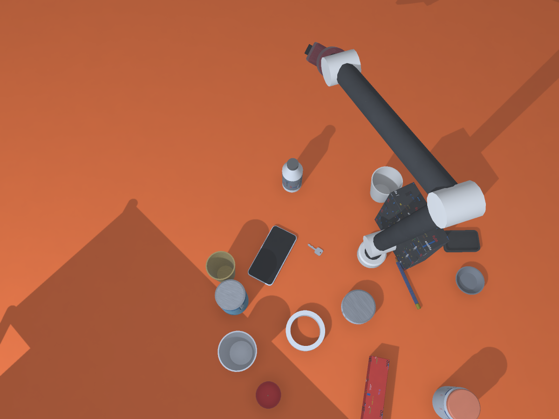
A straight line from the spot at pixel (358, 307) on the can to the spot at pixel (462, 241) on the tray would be 13.8 inches long.
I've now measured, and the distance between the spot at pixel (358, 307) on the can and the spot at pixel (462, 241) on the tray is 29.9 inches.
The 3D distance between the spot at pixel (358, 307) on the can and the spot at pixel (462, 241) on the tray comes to 29.9 inches.
